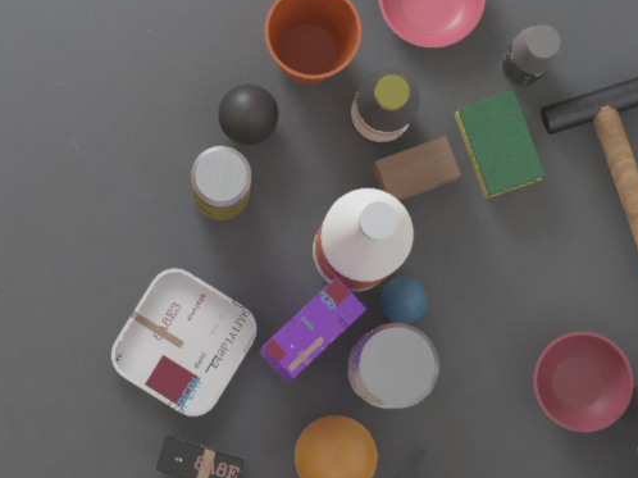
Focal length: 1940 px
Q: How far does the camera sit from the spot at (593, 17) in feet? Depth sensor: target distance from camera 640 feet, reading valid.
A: Roughly 6.1 feet. The 640 feet figure must have the wrong number or unit.
